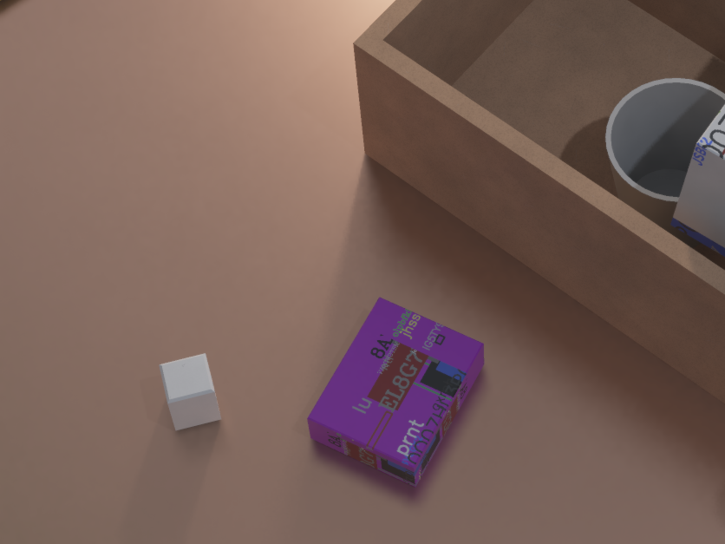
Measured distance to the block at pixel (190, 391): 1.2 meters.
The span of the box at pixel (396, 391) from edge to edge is 0.07 meters.
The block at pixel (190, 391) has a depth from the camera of 1.2 meters.
